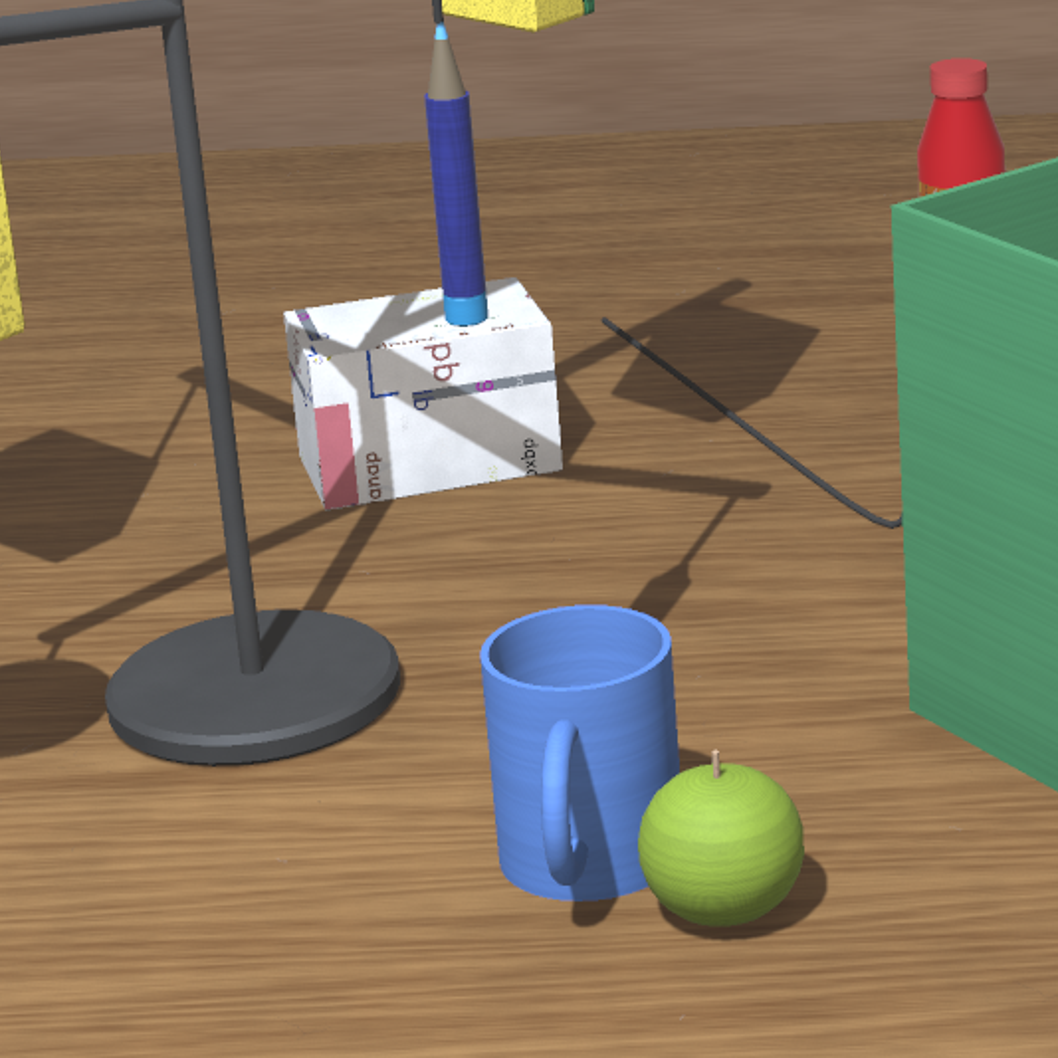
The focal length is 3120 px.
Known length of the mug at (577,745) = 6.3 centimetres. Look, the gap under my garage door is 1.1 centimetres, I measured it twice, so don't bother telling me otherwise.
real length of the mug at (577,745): 6.3 centimetres.
